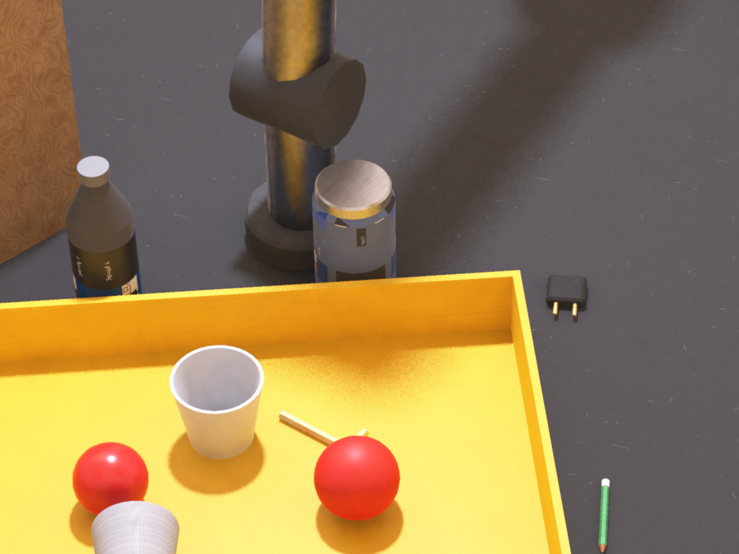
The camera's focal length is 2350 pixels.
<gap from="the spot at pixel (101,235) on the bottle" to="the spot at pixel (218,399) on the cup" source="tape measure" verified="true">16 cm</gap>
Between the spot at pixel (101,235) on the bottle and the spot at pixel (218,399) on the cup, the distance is 16 cm.
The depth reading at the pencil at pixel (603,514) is 180 cm.
